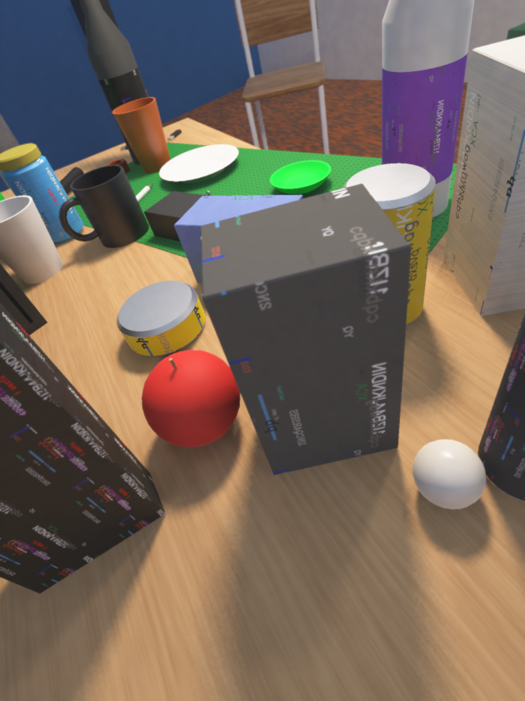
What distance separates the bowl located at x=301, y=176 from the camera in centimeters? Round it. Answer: 60
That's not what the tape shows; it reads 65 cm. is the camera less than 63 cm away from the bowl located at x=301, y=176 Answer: no
